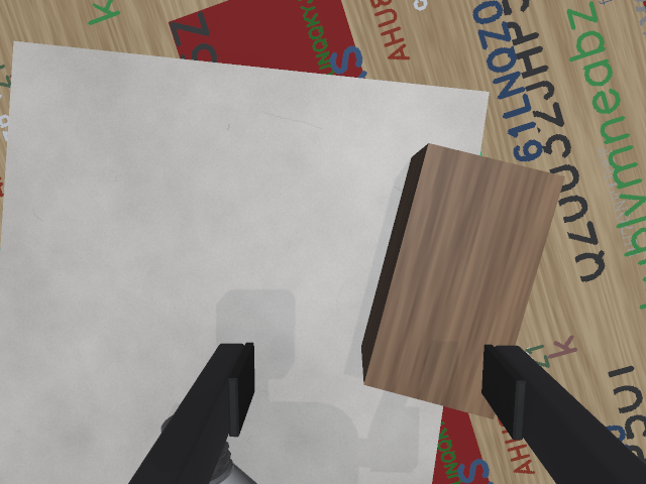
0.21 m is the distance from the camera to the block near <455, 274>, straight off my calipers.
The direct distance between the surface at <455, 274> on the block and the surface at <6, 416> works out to 0.285 m.
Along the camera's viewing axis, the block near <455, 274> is 0.21 m out.
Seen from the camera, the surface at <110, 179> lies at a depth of 0.277 m.
